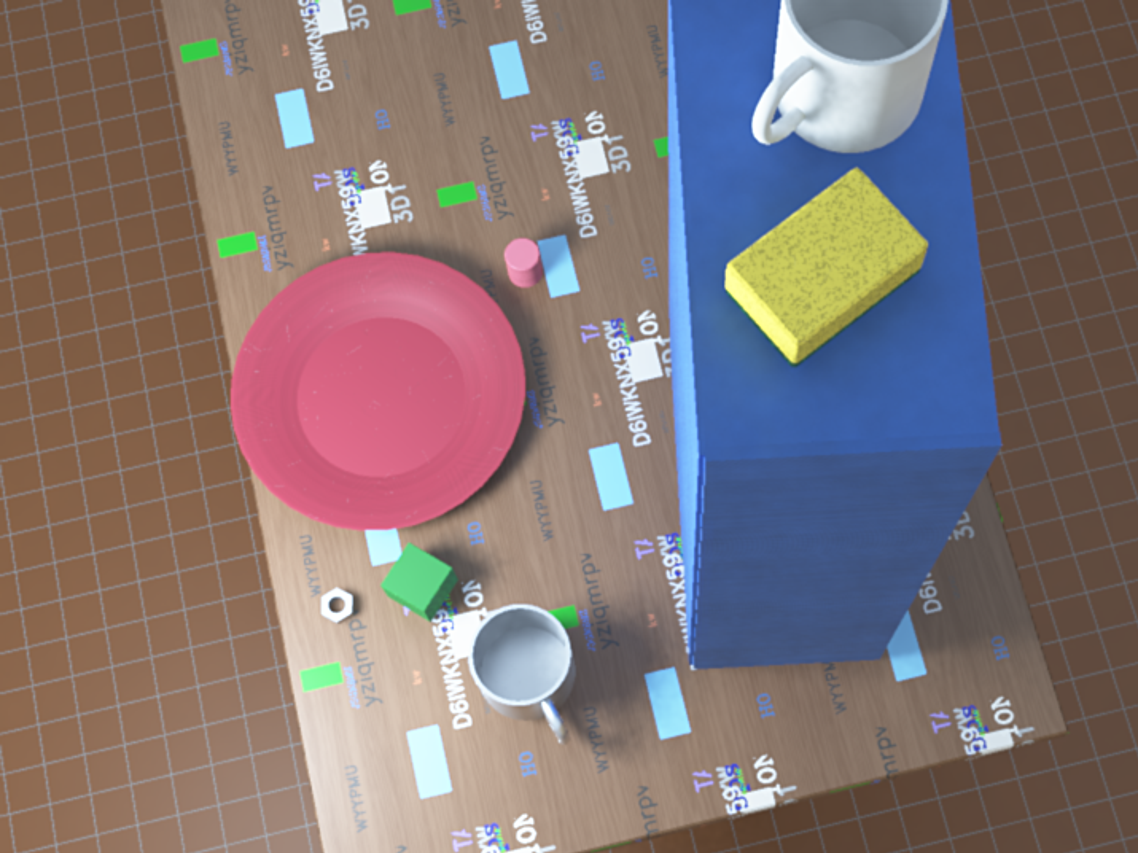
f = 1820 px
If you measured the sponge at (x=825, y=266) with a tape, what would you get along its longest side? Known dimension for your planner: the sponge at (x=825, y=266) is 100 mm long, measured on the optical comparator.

100 mm

